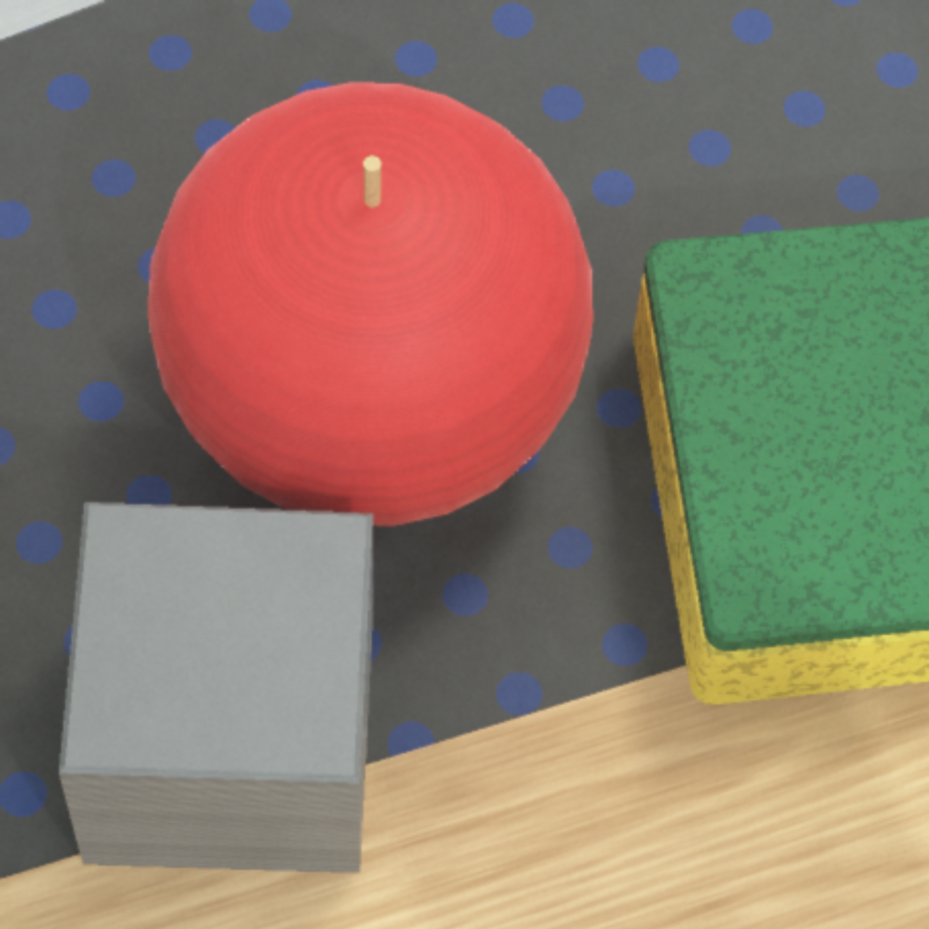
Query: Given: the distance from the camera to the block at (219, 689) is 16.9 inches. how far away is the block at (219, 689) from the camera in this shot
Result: 16.9 inches
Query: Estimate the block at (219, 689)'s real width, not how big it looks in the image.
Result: 1.7 inches
